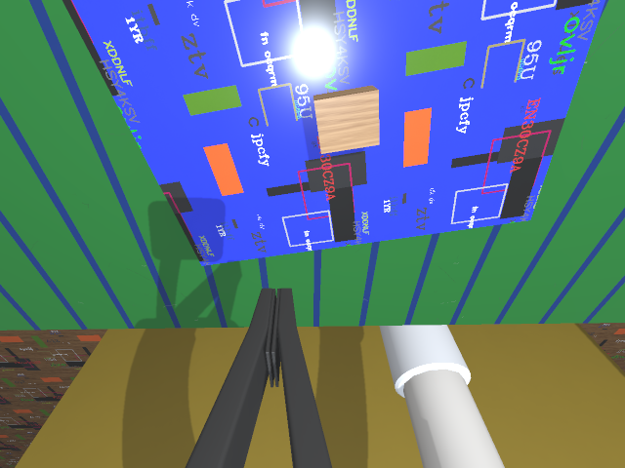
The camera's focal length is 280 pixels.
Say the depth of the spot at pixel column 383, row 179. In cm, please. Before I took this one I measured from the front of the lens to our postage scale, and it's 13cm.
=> 18.2cm
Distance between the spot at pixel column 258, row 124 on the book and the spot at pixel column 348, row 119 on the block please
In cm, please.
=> 5.2cm
